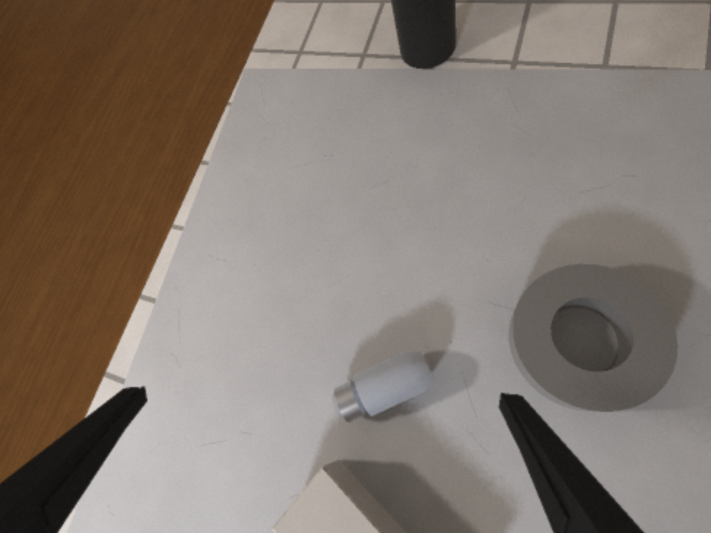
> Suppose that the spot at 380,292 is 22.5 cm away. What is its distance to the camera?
22.5 cm.
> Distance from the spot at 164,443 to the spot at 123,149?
129 cm.
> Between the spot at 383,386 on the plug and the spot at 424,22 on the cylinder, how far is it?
20.2 cm.
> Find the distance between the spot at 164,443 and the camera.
22.7 cm.
